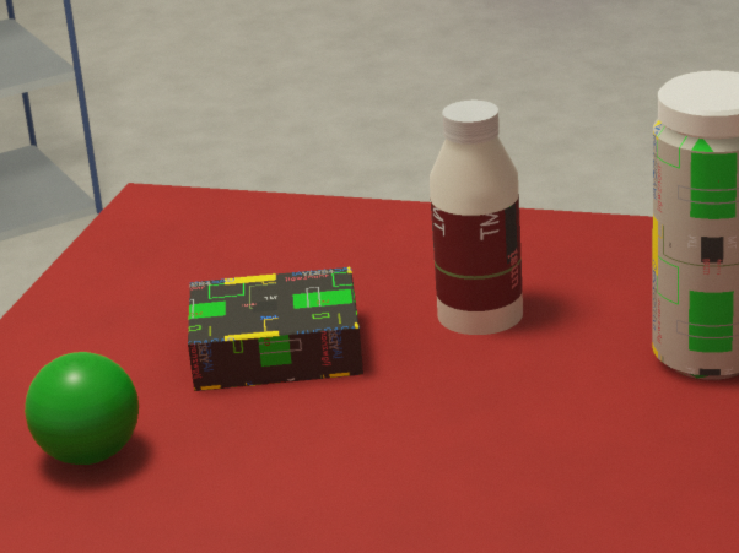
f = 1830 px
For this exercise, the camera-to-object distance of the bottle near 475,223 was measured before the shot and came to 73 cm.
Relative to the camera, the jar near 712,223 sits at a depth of 67 cm.
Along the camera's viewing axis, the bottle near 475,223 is 73 cm out.
